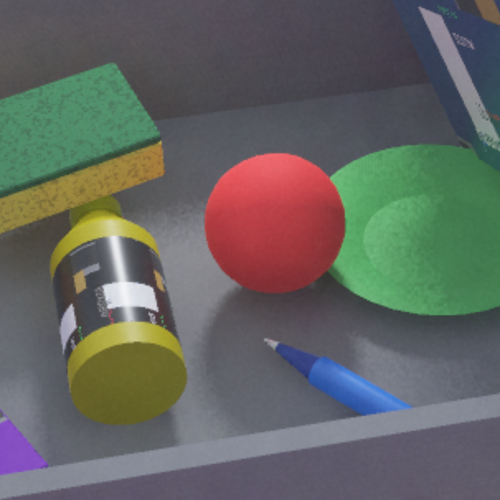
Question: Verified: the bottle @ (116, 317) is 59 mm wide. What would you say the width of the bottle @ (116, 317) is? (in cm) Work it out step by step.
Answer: True span = 5.9 cm (as stated)
No estimate is needed, so the answer is 5.9 cm.
